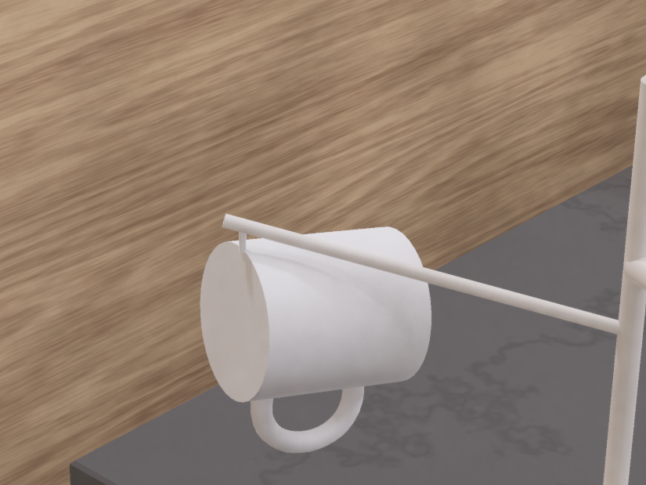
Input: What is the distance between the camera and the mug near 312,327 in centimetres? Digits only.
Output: 94.2
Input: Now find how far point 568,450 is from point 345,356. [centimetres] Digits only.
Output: 22.1
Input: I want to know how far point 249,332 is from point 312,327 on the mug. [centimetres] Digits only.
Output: 2.9
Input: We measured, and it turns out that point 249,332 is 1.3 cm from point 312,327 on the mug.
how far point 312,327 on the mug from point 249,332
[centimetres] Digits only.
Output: 1.3
